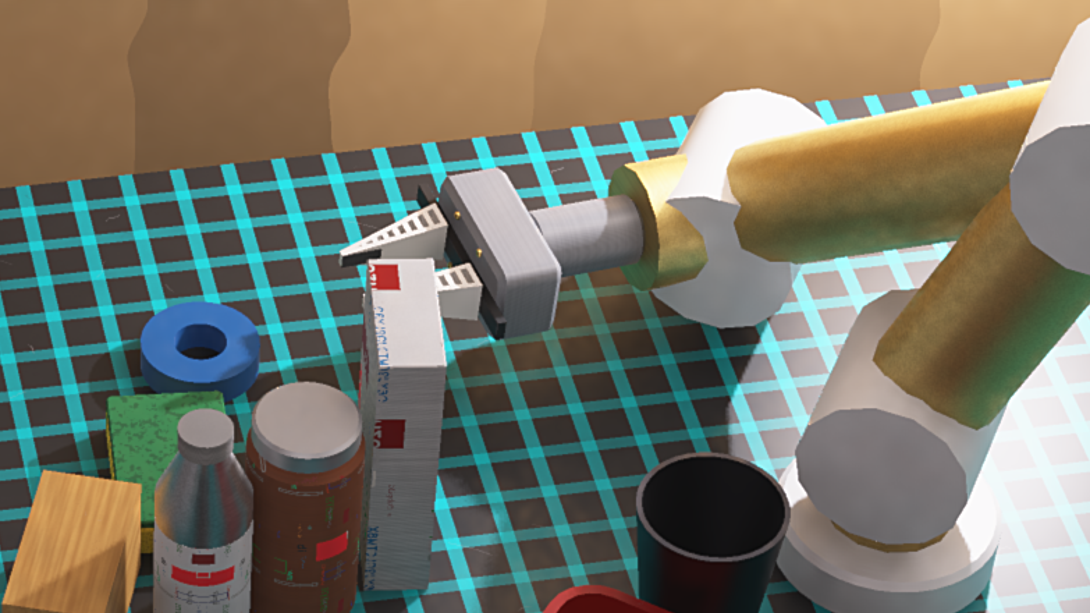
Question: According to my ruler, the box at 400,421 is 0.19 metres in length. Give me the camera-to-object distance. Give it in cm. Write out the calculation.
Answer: Real size ≈ 19.0 cm, as given
Endpoints: (389, 588), (410, 259)
Apparent size = √((410 - 389)² + (588 - 259)²) = 330 px
Focal length ≈ 4020 px
Depth = focal length · real size / apparent size = 4020 · 19.0 / 330 = 231.5 cm
